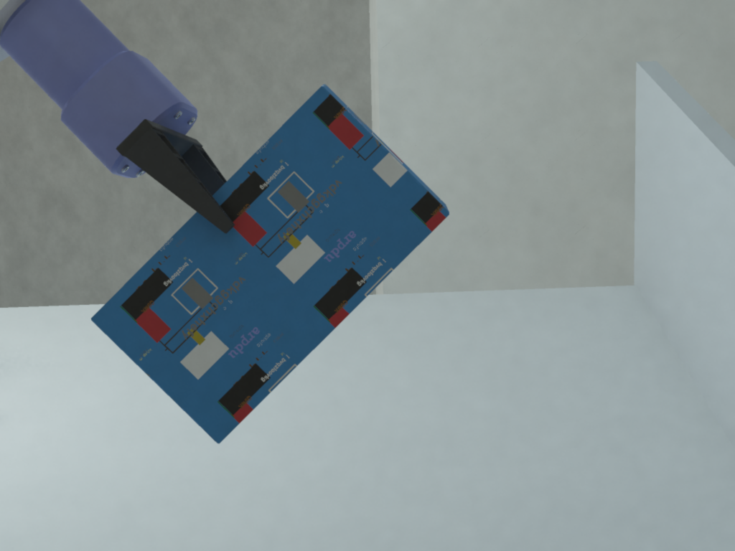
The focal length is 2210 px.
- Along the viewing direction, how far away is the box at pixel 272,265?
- ~45 inches
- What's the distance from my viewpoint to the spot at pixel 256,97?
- ~163.7 inches
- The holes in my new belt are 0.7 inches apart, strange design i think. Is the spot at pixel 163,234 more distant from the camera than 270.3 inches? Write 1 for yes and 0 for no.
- 0
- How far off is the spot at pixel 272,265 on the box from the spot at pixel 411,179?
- ~3.3 inches
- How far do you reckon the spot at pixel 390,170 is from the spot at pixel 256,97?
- ~119.7 inches
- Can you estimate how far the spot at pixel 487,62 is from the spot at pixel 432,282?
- ~10.6 inches
